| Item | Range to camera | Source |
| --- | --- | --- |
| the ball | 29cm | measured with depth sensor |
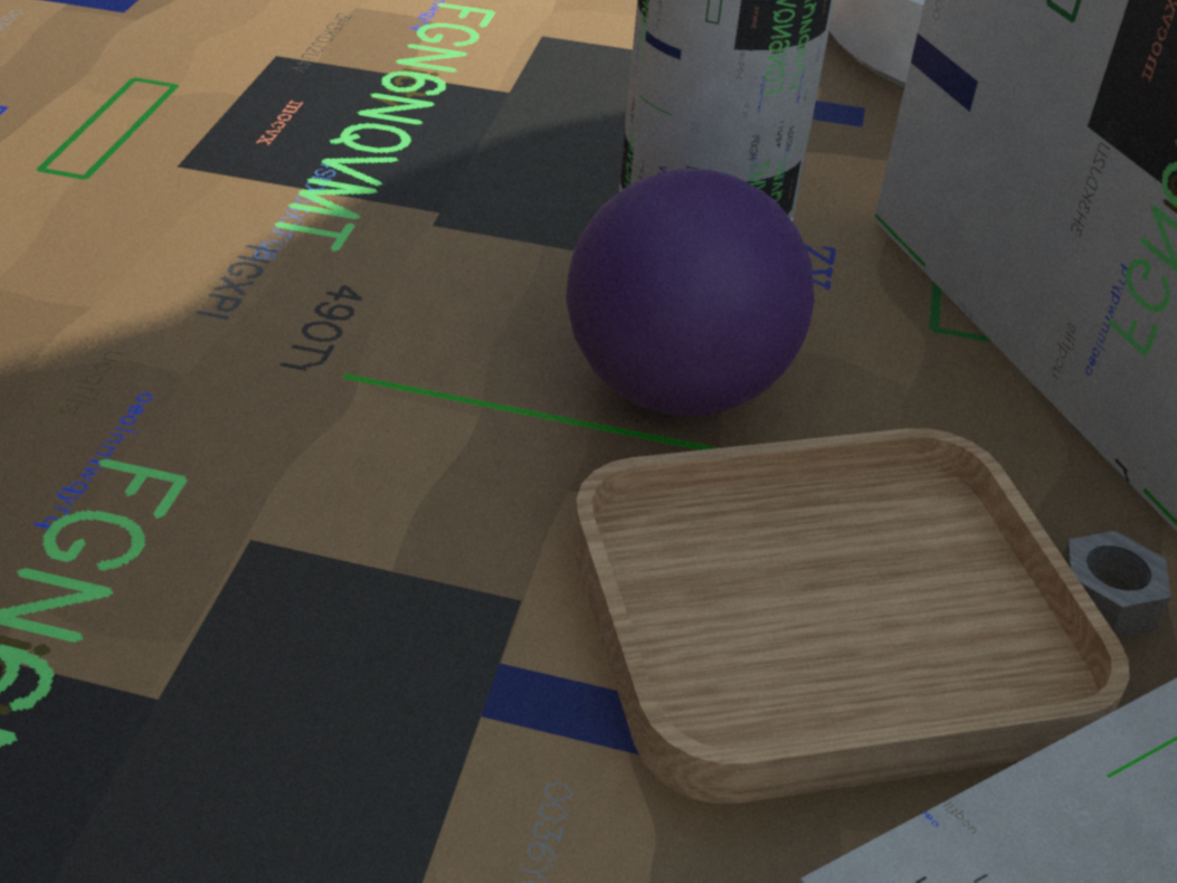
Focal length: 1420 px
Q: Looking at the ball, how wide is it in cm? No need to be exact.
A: 5
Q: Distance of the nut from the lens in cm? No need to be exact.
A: 29
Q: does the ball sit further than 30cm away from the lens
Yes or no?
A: no
